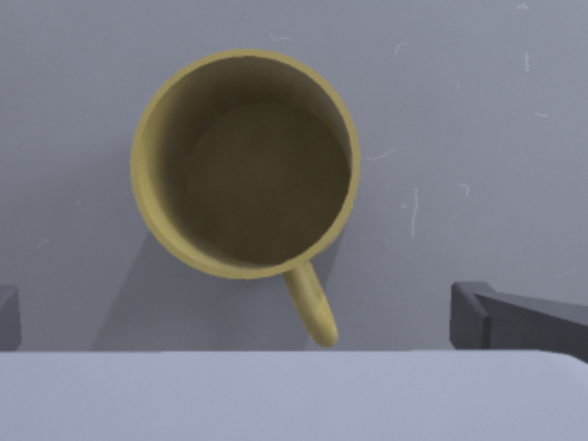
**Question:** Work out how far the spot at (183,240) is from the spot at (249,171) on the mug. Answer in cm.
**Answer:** roughly 7.7 cm

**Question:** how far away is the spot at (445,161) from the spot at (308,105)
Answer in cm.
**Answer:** roughly 7.5 cm

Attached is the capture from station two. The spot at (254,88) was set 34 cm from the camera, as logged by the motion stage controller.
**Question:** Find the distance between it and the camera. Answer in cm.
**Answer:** 34 cm

